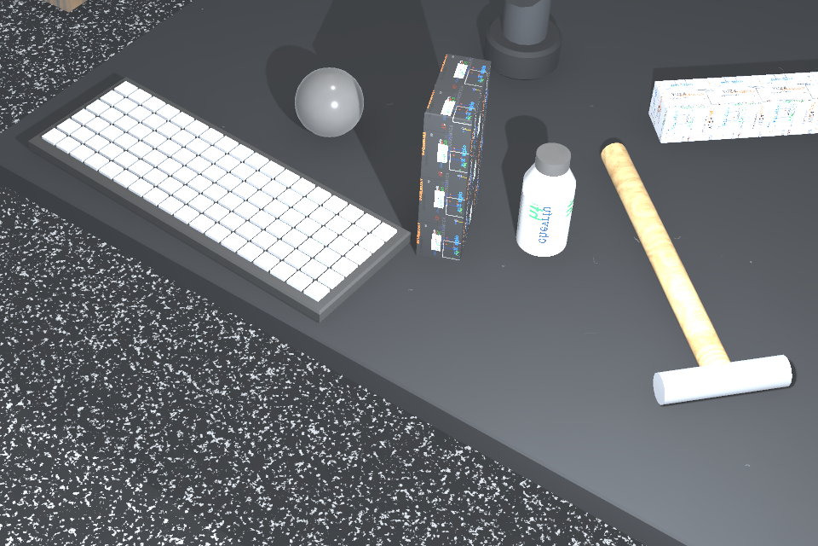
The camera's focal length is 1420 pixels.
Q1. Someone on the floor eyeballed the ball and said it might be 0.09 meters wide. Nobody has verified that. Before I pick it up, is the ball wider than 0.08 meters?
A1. no

